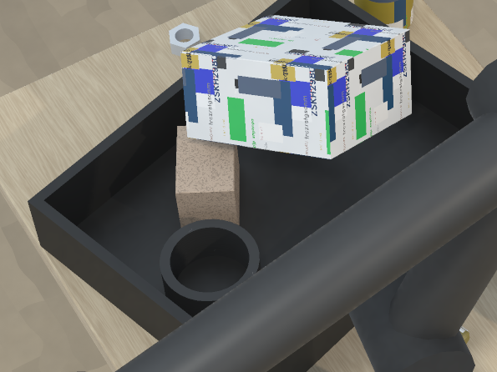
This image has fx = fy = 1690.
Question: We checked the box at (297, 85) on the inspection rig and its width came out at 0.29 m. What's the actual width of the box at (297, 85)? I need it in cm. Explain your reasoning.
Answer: Real span ≈ 29.0 cm, as given
So the width is 29.0 cm.
